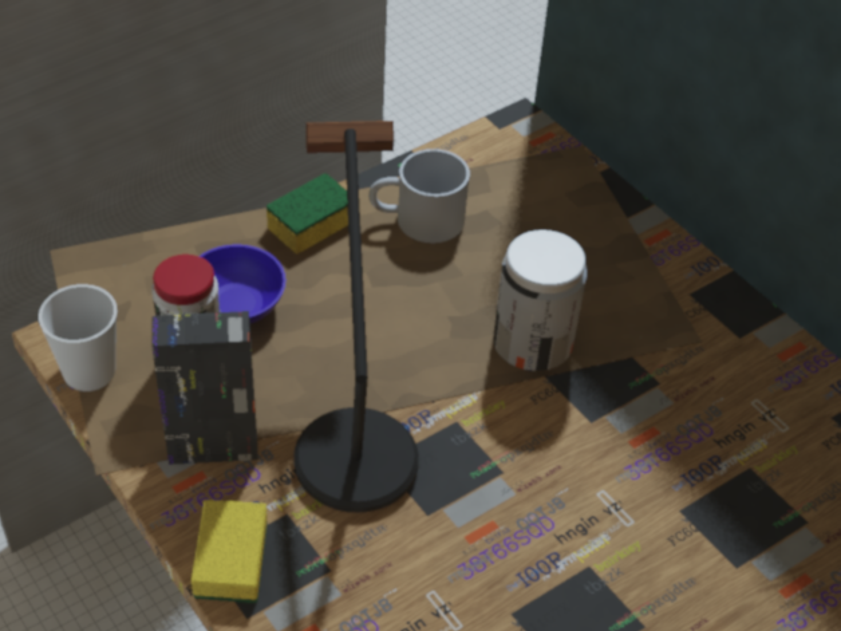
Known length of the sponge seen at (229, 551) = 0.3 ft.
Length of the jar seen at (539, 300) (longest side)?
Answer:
0.5 ft.
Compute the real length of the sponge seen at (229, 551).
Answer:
0.3 ft.
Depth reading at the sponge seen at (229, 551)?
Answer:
4.1 ft.
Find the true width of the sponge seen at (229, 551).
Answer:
0.2 ft.
